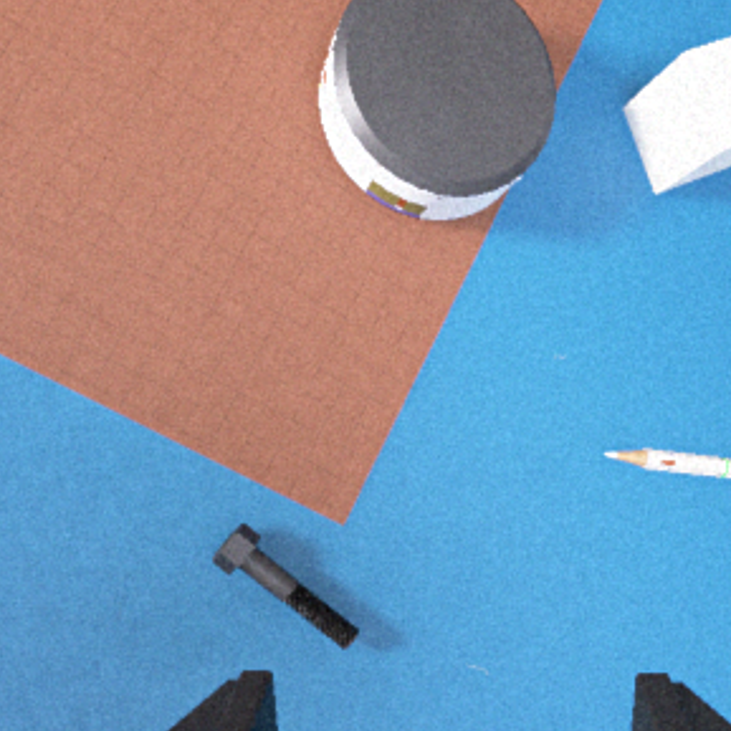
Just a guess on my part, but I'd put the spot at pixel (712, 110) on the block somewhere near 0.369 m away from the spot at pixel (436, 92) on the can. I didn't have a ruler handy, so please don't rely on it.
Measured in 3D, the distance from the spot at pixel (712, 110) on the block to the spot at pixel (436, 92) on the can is 0.107 m.
